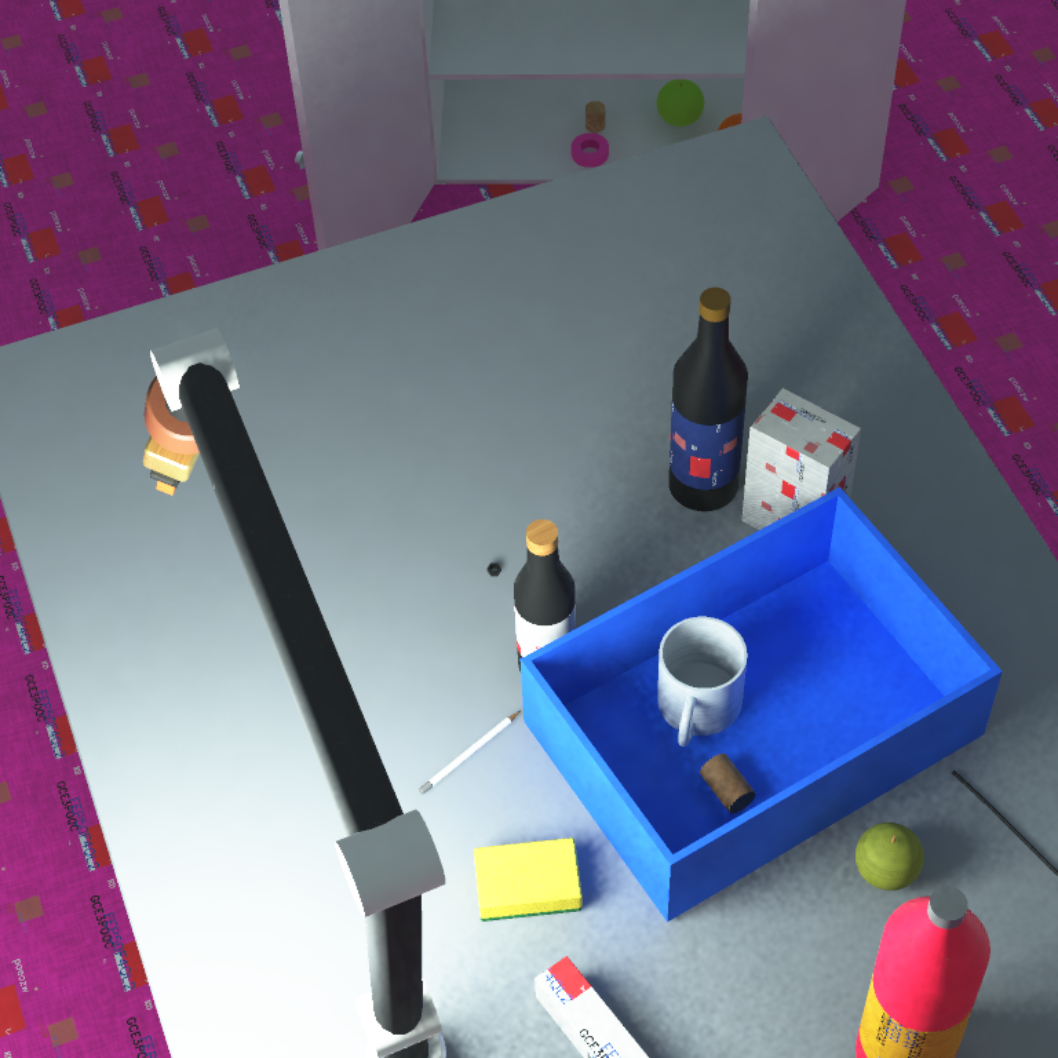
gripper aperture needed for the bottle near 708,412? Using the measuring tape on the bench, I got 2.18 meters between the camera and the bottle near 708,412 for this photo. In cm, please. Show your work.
Depth ≈ 218.0 cm, as given
Edge pixels: (673, 397), (745, 401)
Span in pixels = √((745 − 673)² + (401 − 397)²) = 72 px
Focal length ≈ 2150 px
Physical span = depth × span in pixels / focal length = 218.0 × 72 / 2150 = 7.3 cm
